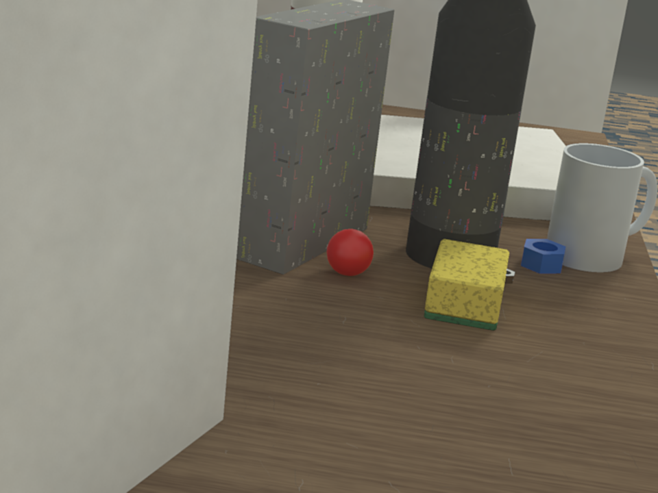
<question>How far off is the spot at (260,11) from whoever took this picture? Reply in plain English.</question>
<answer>About 1753 millimeters from the camera.</answer>
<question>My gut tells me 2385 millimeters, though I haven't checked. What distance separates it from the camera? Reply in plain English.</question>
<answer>Roughly 1753 millimeters.</answer>
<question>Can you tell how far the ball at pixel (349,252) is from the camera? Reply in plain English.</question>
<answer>The camera is 1049 millimeters from the ball at pixel (349,252).</answer>
